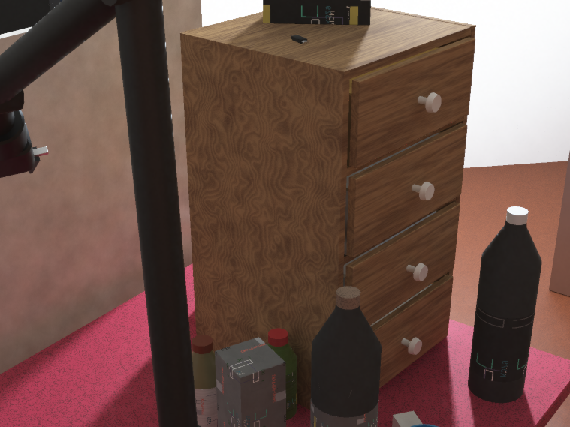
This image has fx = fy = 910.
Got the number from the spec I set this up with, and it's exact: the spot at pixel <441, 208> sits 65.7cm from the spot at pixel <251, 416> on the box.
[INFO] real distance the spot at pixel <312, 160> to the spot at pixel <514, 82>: 397.4cm.
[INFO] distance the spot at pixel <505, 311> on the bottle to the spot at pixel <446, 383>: 23.6cm.
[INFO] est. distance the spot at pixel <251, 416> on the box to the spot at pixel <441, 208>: 65.7cm.
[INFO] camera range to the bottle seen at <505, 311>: 171.8cm.
